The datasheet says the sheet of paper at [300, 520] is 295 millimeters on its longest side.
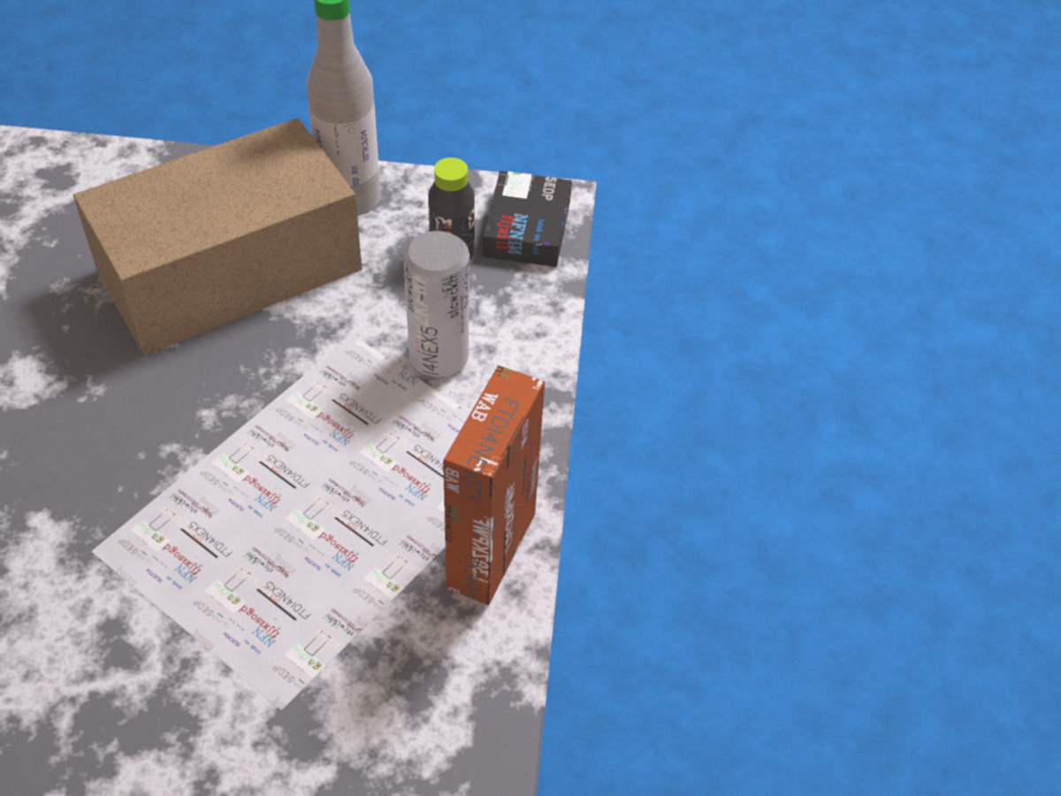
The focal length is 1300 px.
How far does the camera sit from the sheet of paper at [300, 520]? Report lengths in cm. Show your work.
True span = 29.5 cm (from the question)
Edge pixels: (186, 630), (430, 386)
Apparent span = sqrt((430 - 186)**2 + (630 - 386)**2) = 345 px
Distance from the camera = focal length * true span / apparent span = 1300 * 29.5 / 345 = 111.2 cm
